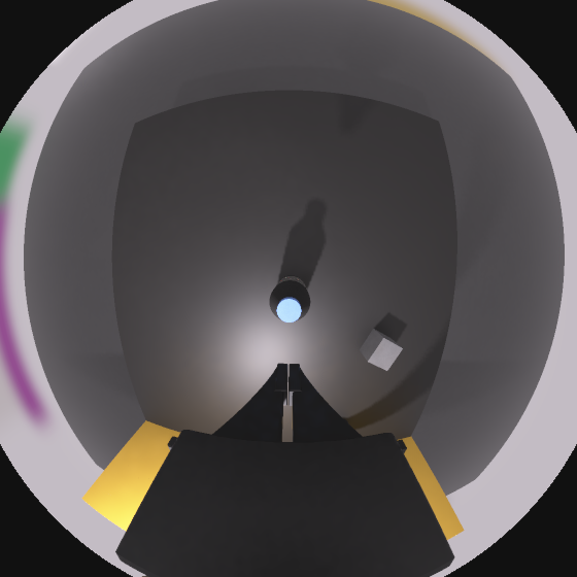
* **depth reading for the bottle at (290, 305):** 10 inches
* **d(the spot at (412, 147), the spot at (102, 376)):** 109 inches
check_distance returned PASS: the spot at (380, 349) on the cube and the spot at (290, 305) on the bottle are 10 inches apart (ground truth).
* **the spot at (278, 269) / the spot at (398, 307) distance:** 12 inches
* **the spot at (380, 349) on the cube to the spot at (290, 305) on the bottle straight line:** 10 inches
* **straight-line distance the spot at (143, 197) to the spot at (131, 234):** 4 inches
